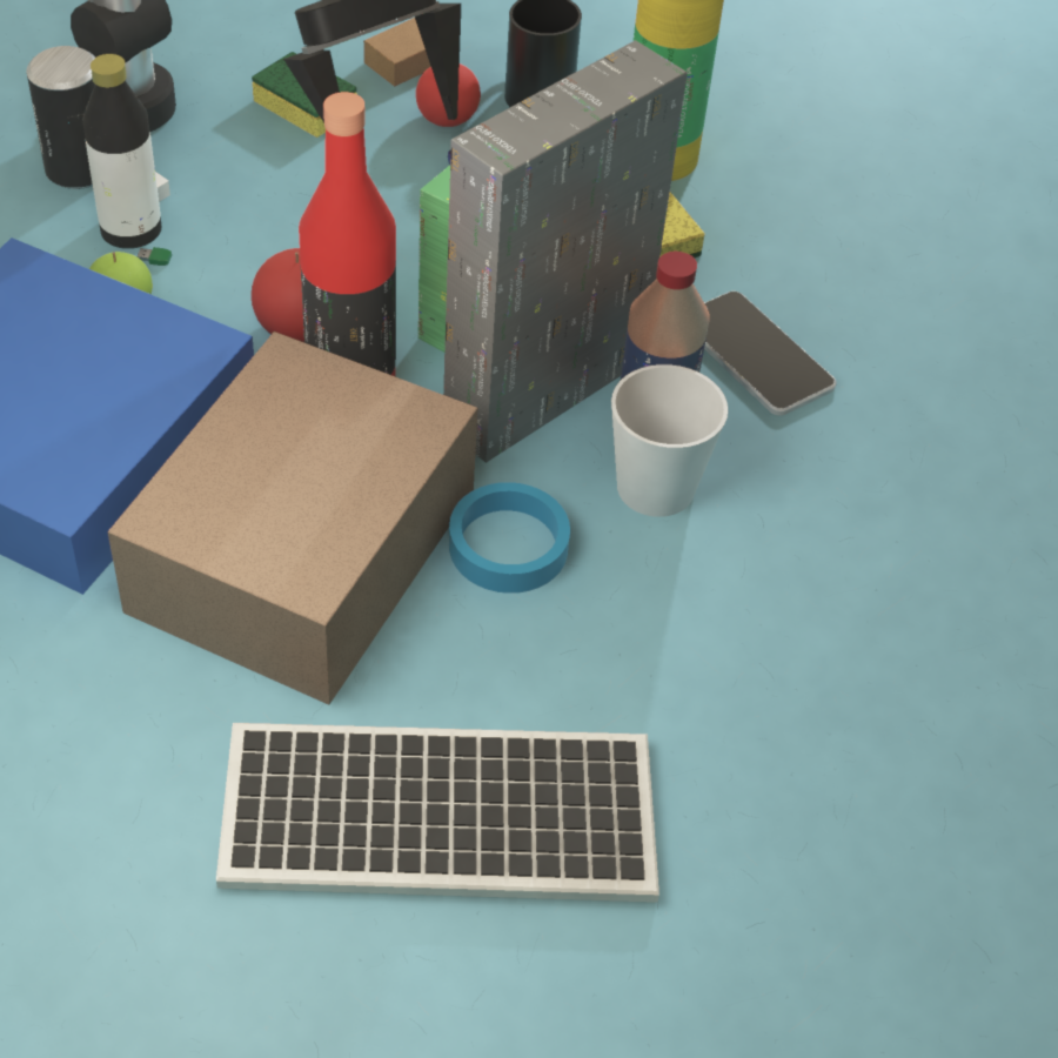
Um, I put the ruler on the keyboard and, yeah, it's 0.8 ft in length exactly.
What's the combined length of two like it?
1.6 ft

